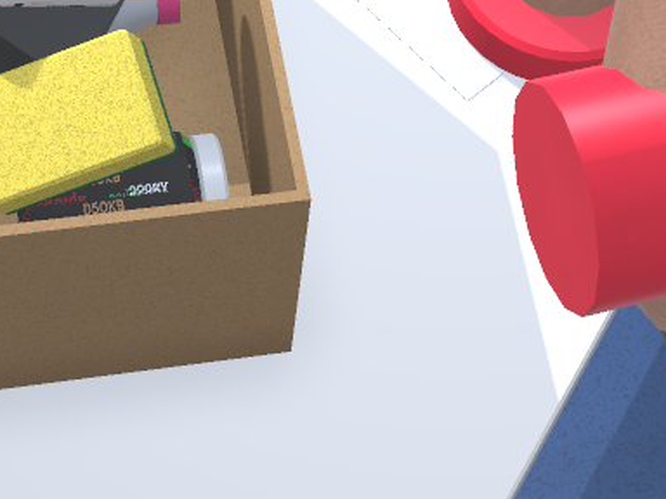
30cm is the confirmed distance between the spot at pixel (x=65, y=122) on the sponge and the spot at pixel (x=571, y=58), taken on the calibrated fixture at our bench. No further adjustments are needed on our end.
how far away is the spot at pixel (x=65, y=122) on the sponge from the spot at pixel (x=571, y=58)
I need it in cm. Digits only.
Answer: 30
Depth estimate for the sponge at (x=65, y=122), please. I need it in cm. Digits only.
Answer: 119
